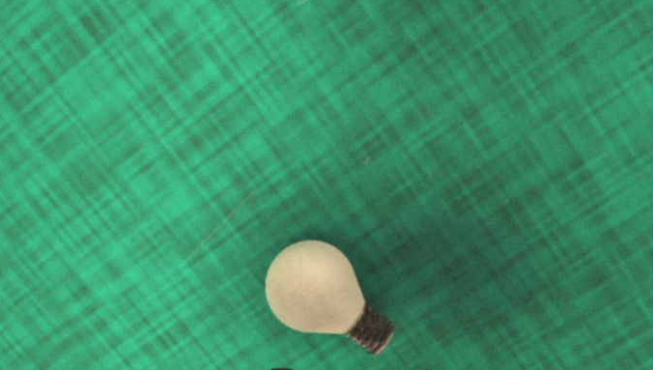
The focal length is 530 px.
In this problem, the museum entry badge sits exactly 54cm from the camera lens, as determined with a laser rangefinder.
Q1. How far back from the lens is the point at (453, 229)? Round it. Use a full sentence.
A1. Seen from the camera, the point at (453, 229) lies at a depth of 19cm.

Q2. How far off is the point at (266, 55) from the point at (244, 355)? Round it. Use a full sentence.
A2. A straight line from the point at (244, 355) to the point at (266, 55) would be 11cm long.

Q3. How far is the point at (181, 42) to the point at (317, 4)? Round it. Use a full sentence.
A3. The point at (181, 42) and the point at (317, 4) are 5cm apart.

